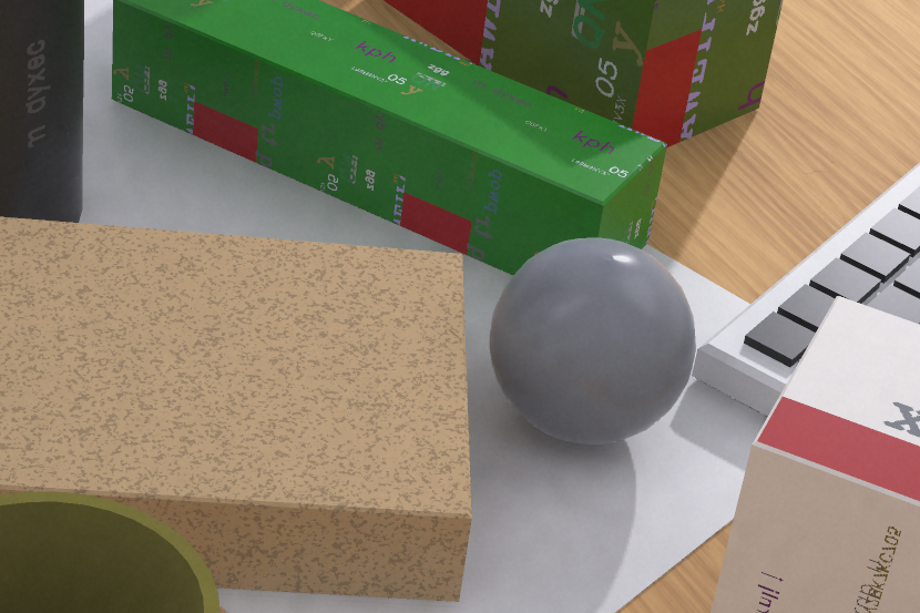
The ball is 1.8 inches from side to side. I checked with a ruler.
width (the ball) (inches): 1.8
